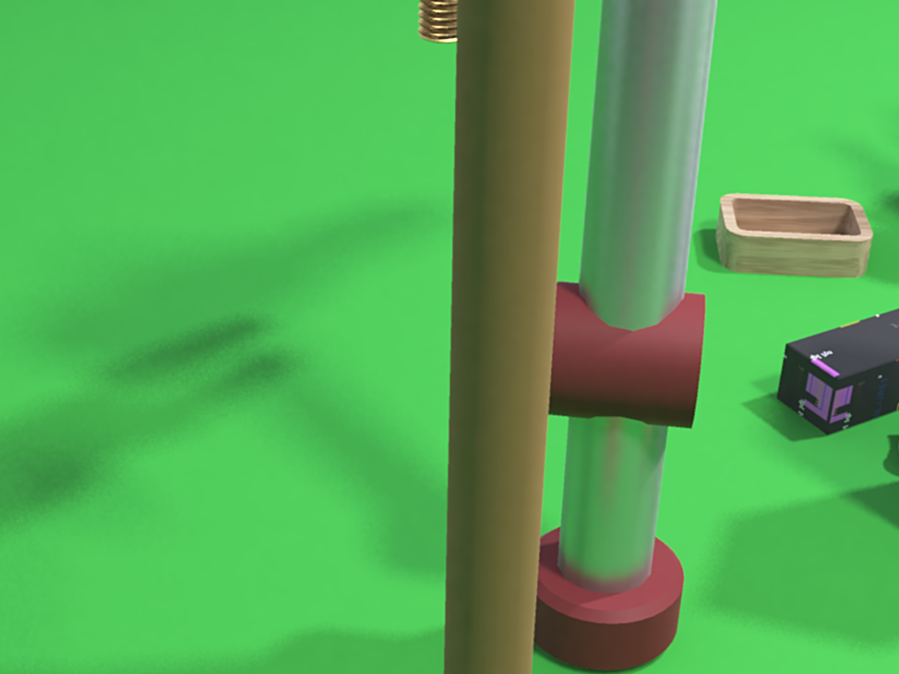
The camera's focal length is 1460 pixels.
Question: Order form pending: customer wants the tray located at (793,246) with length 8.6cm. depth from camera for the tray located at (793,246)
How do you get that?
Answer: True size ≈ 10.1 cm
Endpoints: (716, 232), (871, 239)
Size in the image = √((871 - 716)² + (239 - 232)²) = 155 px
Distance = focal length · true size / size in the image = 1460 · 10.1 / 155 = 95.1 cm
